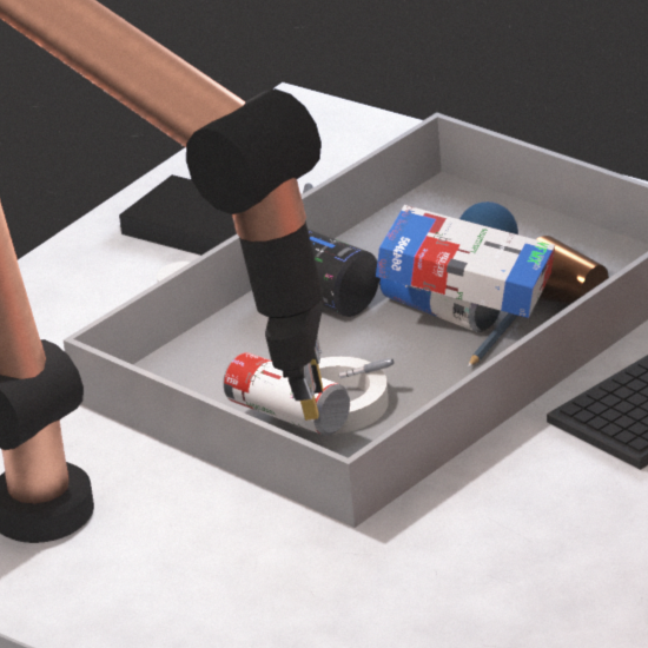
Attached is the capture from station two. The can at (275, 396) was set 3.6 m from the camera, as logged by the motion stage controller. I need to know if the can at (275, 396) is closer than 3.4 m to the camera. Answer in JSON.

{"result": false}

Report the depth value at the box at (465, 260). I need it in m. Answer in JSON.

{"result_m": 3.73}

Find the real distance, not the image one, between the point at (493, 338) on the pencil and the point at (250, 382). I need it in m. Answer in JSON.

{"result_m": 0.32}

